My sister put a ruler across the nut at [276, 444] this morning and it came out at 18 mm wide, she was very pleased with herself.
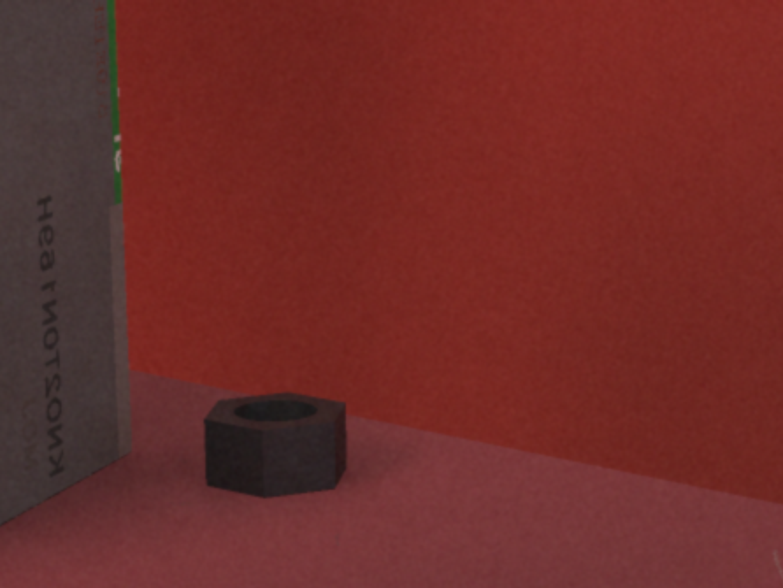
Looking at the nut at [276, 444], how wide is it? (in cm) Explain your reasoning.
True size = 1.8 cm (given)
There's nothing to calculate: the width is 1.8 cm.
